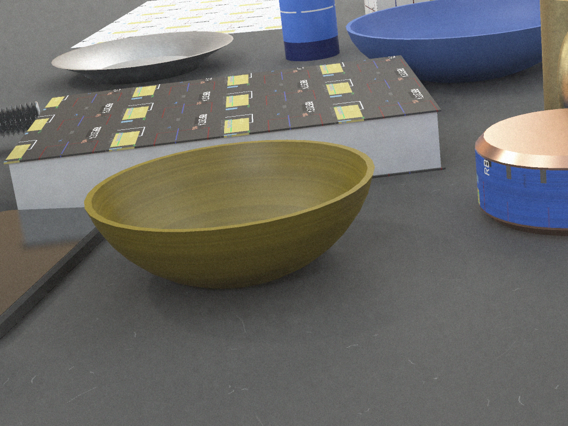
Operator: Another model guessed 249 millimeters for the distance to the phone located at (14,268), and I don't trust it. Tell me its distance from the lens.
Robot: ~477 millimeters.
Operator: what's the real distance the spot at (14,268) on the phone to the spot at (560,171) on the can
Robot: ~234 millimeters.
